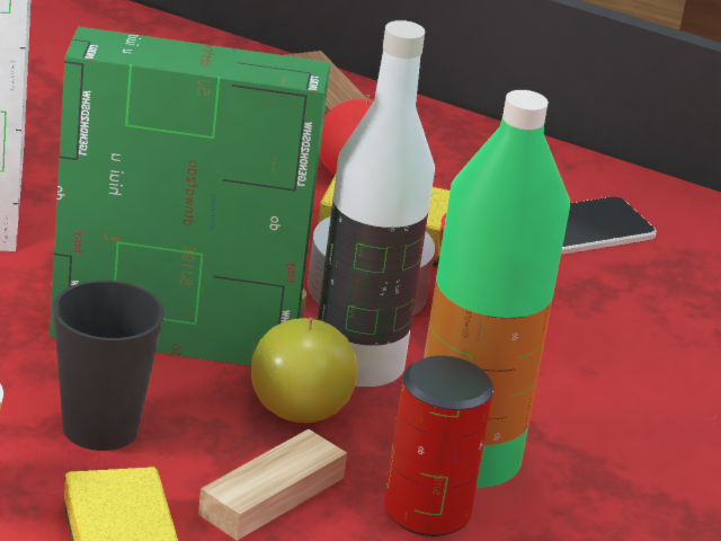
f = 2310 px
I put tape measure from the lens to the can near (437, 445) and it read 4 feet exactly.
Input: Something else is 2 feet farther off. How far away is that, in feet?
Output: Going by the figure you gave, it's 6 feet.
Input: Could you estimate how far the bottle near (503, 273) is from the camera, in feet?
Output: That's 4 feet.
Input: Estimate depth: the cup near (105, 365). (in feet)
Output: Depth: 4 feet.
